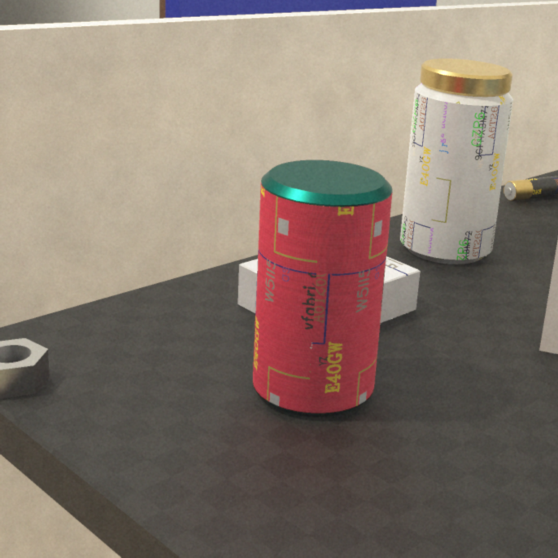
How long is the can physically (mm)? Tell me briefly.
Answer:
133 mm, roughly.
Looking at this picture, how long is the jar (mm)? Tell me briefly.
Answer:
Approximately 150 mm.
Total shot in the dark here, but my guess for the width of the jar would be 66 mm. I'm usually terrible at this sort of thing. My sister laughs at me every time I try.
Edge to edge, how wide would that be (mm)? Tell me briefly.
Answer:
Something like 70 mm.
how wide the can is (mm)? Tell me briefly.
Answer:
Around 64 mm across.
